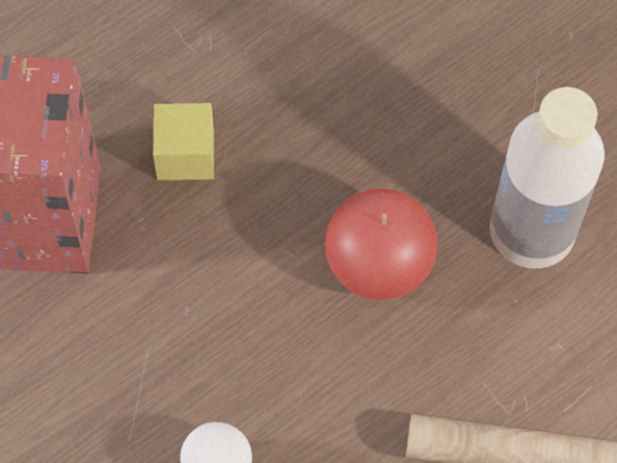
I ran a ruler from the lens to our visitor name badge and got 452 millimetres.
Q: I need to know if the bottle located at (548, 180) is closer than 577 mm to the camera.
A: no
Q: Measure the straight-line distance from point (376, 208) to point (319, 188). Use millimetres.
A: 78 mm
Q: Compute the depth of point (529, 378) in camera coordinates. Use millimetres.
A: 1020 mm
